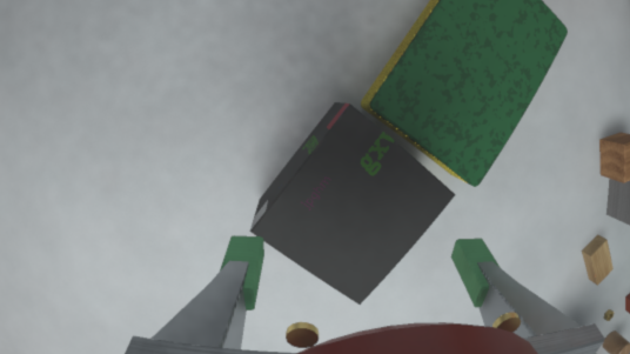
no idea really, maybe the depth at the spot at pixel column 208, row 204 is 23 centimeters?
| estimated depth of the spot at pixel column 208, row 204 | 19.1 centimeters |
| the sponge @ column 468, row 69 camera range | 15.5 centimeters |
